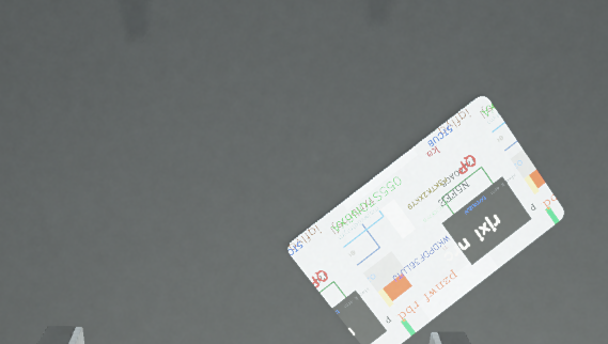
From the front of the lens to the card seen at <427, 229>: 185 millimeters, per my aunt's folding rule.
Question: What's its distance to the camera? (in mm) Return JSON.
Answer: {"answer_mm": 185}

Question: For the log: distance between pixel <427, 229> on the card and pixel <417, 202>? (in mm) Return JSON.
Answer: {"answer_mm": 9}

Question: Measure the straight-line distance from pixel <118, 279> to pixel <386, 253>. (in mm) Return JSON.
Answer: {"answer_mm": 76}

